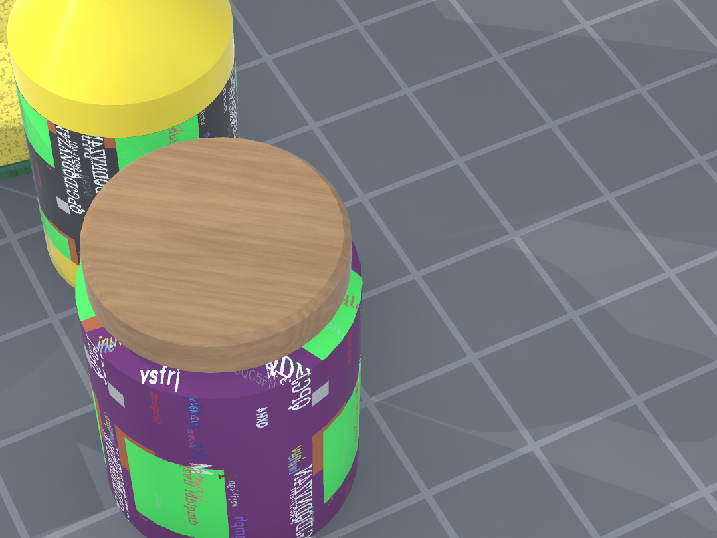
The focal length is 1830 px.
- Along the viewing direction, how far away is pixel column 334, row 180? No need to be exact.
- Approximately 0.63 m.
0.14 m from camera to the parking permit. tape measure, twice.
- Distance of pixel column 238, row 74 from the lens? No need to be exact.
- Approximately 0.66 m.
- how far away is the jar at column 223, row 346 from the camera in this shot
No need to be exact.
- Approximately 0.45 m.
